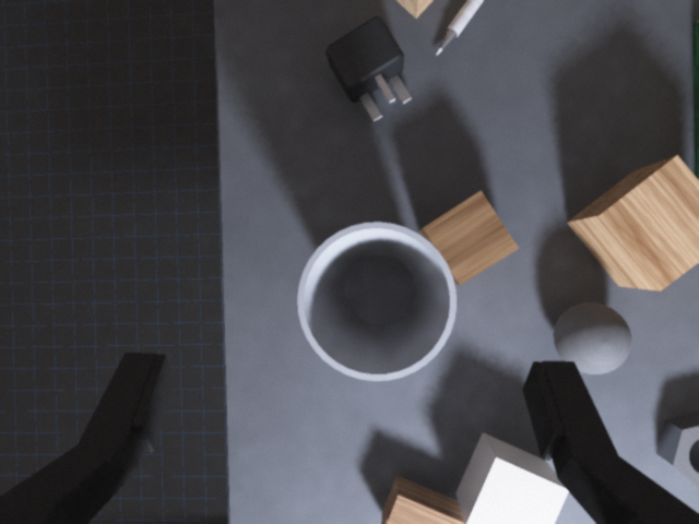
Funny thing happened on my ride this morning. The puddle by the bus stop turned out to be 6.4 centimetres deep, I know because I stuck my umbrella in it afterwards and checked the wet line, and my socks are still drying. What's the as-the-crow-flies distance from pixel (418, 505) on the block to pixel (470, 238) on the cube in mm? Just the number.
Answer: 165
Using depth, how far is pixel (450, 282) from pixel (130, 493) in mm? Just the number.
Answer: 1149
